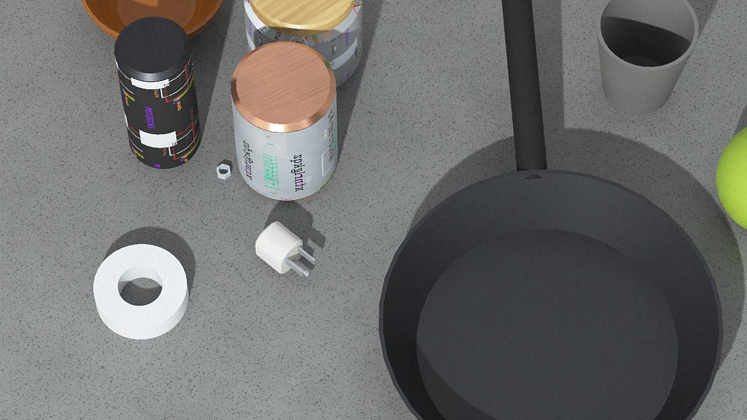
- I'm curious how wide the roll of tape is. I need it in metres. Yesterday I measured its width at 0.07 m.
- 0.07 m
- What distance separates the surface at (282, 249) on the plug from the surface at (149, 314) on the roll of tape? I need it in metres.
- 0.11 m
